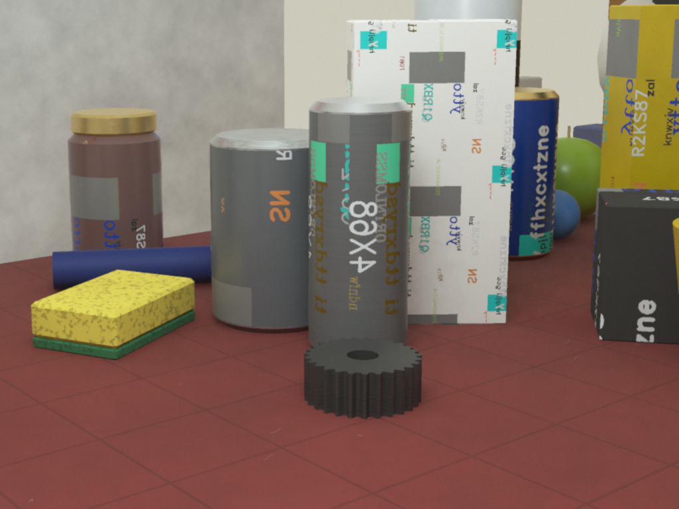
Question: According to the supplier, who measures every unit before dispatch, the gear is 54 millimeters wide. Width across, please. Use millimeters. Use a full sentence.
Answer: Width-wise, the gear comes in at 54 millimeters.

